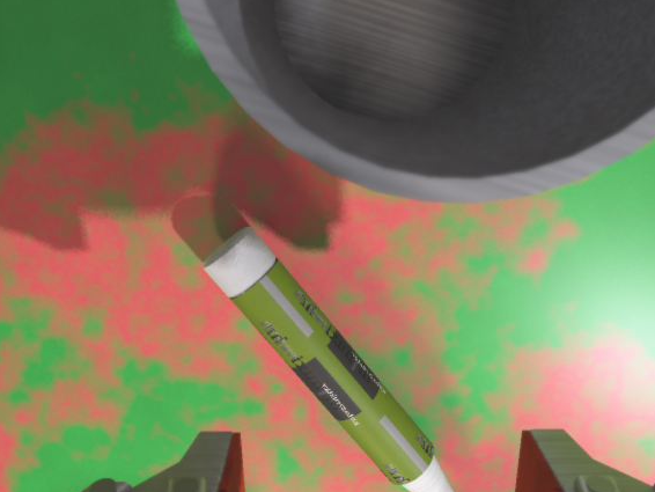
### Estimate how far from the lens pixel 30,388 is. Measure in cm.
19 centimetres.

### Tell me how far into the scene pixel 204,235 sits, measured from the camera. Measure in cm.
17.3 centimetres.

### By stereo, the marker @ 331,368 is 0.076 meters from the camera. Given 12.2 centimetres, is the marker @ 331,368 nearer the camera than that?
Yes.

